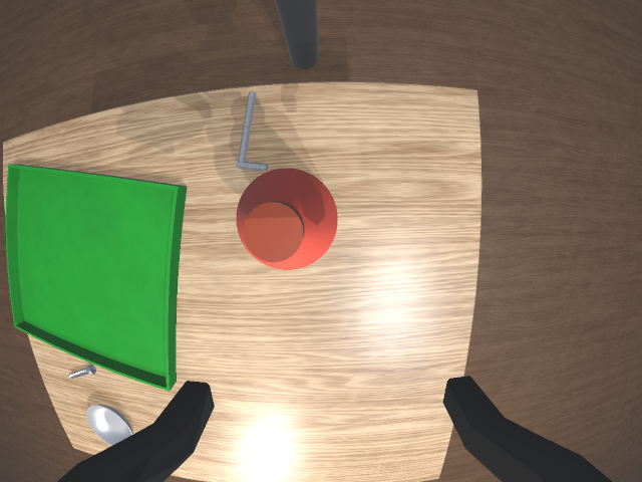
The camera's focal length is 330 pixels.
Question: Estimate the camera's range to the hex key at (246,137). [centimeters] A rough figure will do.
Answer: 34

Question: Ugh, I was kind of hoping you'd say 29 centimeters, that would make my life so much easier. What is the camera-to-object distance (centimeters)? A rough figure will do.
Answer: 34

